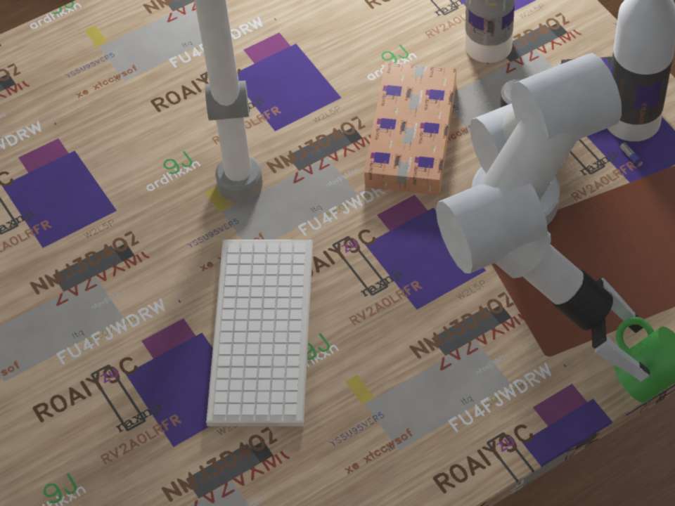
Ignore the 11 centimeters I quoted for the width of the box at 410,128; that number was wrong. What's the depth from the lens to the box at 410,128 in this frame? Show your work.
Real size ≈ 11.4 cm
Edges: (373, 122), (448, 133)
Size in the image = √((448 - 373)² + (133 - 122)²) = 76 px
Focal length ≈ 1610 px
Depth = focal length × real size / size in the image = 1610 × 11.4 / 76 = 241.5 cm
